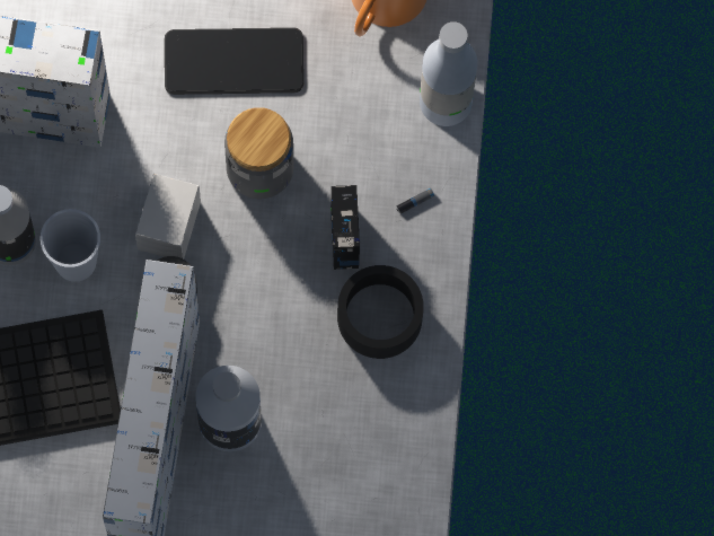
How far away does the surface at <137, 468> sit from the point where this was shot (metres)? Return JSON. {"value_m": 3.9}
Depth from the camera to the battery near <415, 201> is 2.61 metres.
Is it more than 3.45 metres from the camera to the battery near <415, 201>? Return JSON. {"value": false}
